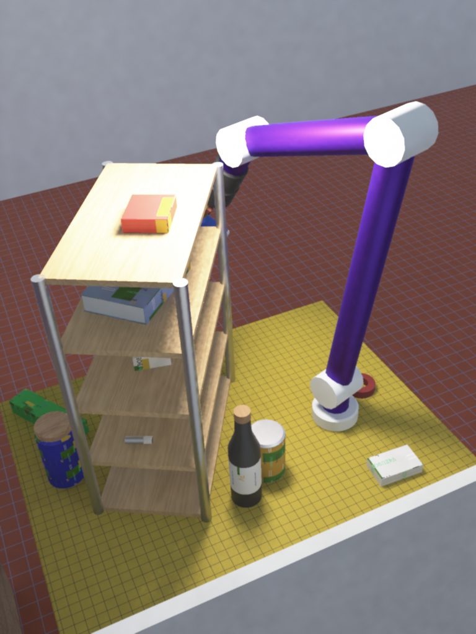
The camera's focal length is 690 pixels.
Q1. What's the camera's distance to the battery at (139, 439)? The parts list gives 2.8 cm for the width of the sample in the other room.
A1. Roughly 126.3 cm.

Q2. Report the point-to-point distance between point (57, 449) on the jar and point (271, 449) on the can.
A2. Roughly 40.2 cm.

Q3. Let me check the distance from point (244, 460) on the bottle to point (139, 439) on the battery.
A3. Roughly 19.7 cm.

